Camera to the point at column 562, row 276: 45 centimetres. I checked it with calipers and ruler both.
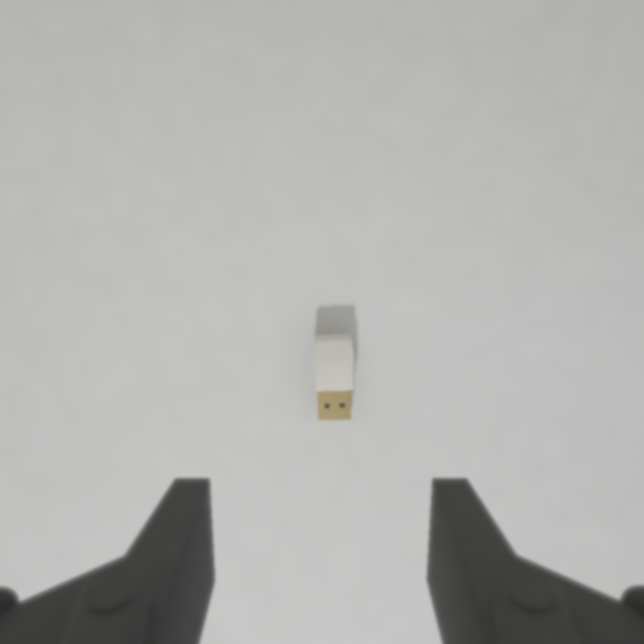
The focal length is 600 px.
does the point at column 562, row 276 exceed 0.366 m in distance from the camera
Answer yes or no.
yes
